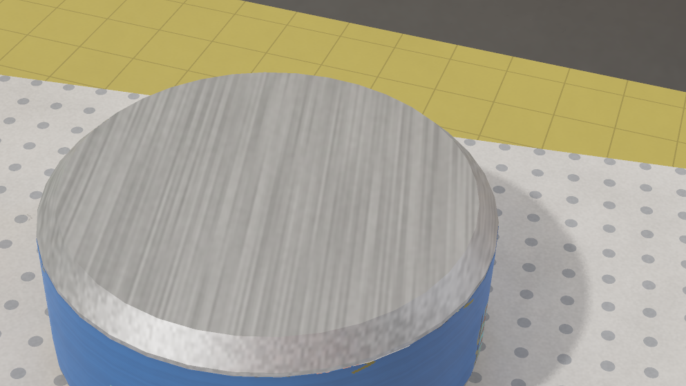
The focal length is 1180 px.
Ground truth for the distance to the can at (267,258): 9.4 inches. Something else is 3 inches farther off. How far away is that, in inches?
12.4
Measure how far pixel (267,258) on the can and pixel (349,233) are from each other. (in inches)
0.7
